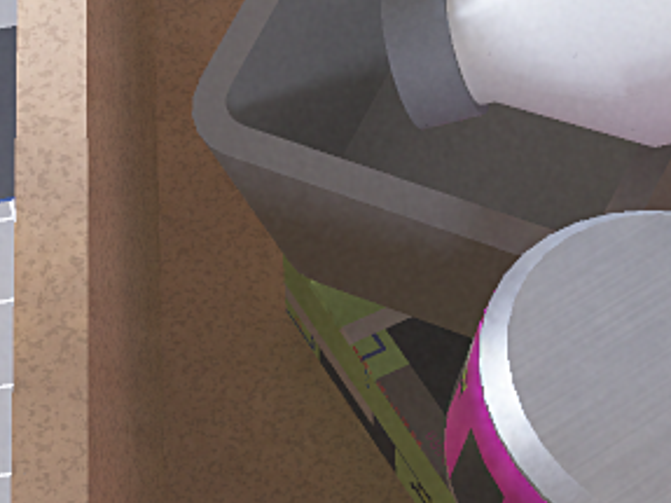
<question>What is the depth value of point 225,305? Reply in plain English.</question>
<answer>Measured from the camera, point 225,305 is 83 centimeters away.</answer>
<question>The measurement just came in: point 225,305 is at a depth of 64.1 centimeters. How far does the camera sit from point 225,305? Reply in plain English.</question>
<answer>In camera coordinates, point 225,305 has a depth of 64.1 centimeters.</answer>
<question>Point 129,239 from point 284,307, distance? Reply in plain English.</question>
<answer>The Euclidean distance from point 129,239 to point 284,307 measures 10.3 centimeters.</answer>
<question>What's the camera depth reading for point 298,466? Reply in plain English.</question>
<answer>Point 298,466 sits 61.7 centimeters from the camera.</answer>
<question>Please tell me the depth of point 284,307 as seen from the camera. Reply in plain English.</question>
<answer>The scene depth at point 284,307 is 64 centimeters.</answer>
